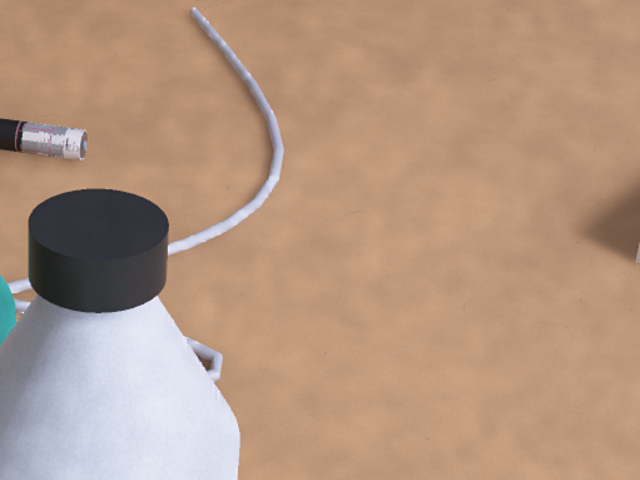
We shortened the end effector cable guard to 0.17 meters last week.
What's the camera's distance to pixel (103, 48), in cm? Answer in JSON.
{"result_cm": 86.4}

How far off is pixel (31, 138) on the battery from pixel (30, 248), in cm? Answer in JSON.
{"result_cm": 41.1}

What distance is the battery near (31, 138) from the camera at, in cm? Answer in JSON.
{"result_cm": 74.9}

